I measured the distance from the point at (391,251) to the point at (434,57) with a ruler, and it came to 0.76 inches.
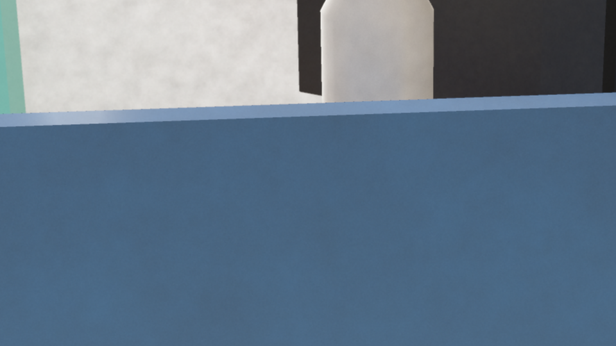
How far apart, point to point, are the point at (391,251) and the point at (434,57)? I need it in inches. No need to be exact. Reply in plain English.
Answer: I think there's been a mix-up: it looks like 25 inches, not 0.76 inches.
